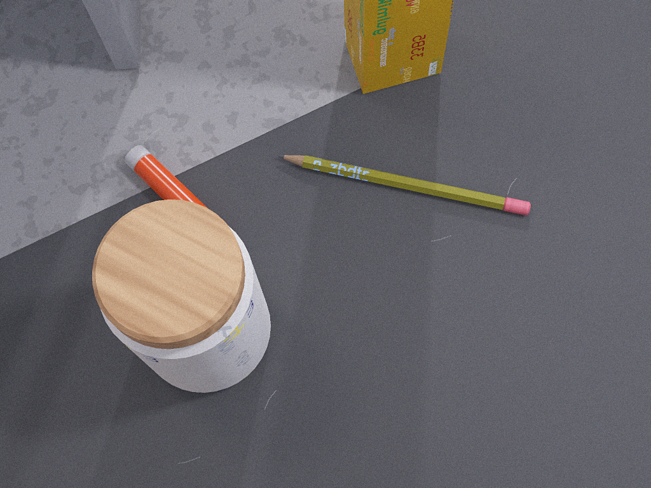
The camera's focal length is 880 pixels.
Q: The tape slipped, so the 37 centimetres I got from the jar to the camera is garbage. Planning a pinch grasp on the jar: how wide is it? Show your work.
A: Distance: about 36.8 cm
Edges: (131, 349), (240, 240)
Apparent size = sqrt((240 - 131)^2 + (349 - 240)^2) = 154 px
Real size = distance * apparent size / focal length = 36.8 * 154 / 880 = 6.4 cm
